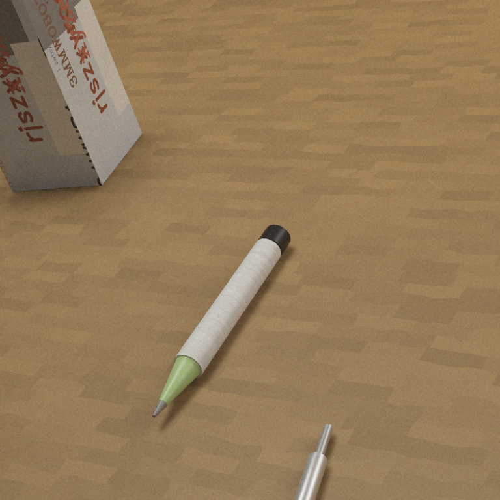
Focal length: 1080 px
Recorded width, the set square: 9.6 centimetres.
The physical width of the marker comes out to 1.4 centimetres.
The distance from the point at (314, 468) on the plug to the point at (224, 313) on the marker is 11.5 centimetres.
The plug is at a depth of 41.9 centimetres.
